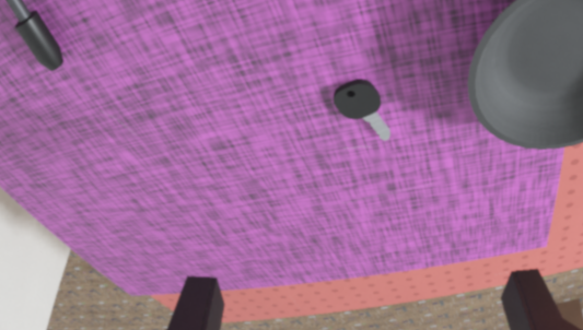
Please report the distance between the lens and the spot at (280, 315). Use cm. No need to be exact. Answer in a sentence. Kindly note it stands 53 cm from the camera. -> The camera is 53 cm from the spot at (280, 315).
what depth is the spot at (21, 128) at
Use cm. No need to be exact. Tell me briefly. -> Depth: 30 cm.
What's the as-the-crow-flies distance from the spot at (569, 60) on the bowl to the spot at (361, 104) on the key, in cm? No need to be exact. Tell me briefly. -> 12 cm
